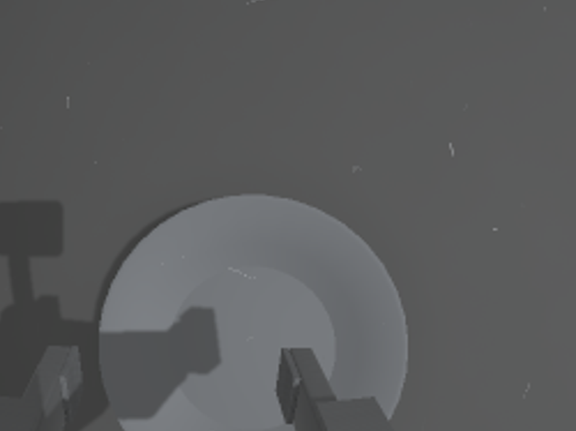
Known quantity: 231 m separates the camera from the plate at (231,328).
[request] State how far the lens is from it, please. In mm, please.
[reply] About 231 mm, going by the photo. Is 231 m a typo?
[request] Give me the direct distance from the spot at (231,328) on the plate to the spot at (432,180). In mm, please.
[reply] approx. 144 mm
